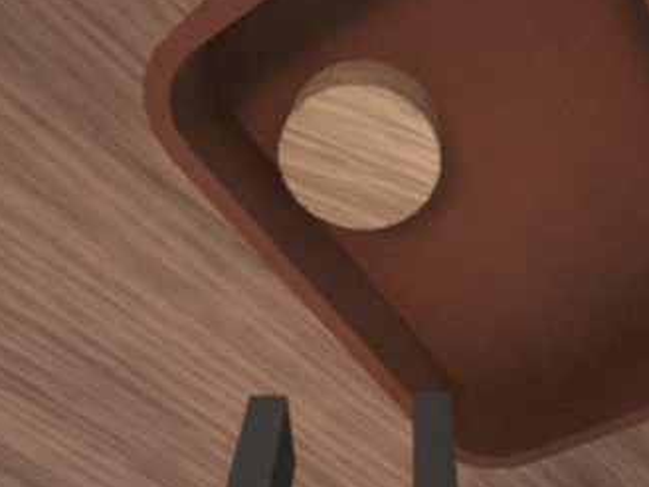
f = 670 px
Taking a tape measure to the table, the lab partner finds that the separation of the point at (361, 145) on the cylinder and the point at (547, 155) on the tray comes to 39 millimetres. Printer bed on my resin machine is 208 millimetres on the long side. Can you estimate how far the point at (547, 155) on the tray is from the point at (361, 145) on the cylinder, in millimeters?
Straight line: 39 millimetres.
